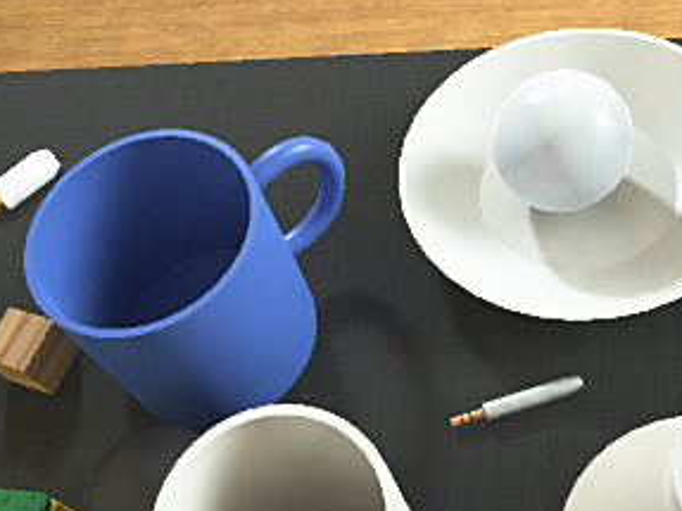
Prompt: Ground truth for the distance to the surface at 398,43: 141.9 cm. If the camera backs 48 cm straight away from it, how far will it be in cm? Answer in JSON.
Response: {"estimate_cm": 189.9}

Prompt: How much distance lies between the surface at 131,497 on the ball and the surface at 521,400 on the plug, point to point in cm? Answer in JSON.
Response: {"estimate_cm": 14.7}

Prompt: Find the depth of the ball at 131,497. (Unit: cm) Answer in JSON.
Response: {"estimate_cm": 29.2}

